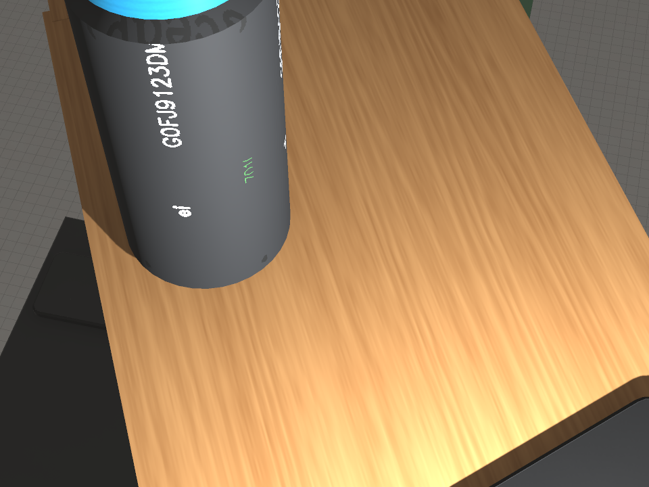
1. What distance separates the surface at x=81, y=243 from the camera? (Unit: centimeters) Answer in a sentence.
Relative to the camera, the surface at x=81, y=243 sits at a depth of 109.6 cm.
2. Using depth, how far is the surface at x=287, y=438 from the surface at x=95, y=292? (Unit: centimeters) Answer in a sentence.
The 3D distance between the surface at x=287, y=438 and the surface at x=95, y=292 comes to 69.3 cm.
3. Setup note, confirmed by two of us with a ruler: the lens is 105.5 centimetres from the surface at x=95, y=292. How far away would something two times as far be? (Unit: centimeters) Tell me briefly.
It works out to 211 cm.
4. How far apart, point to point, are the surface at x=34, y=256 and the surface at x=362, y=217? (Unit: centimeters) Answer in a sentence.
Going straight from the surface at x=34, y=256 to the surface at x=362, y=217 covers 147.5 cm.
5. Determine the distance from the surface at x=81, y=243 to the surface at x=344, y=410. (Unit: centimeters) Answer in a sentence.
The direct distance between the surface at x=81, y=243 and the surface at x=344, y=410 works out to 74.1 cm.
